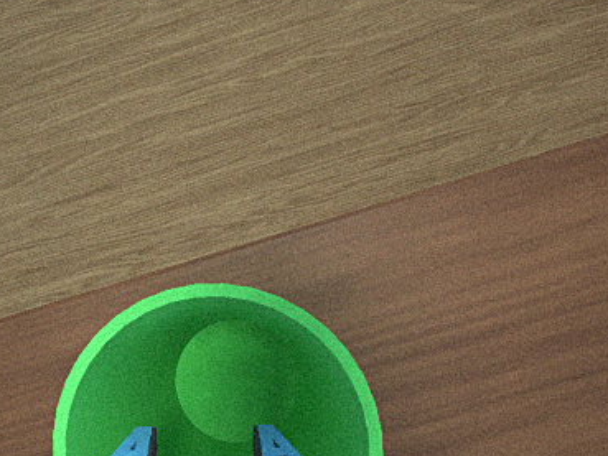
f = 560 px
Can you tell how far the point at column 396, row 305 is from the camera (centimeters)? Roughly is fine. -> Approximately 23 cm
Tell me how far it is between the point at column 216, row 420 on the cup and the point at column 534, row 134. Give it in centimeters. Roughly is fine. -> Approximately 107 cm
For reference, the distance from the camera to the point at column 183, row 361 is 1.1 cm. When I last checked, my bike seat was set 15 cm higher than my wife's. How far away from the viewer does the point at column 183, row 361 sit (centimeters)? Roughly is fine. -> I think there's been a mix-up: it looks like 21 cm, not 1.1 cm.
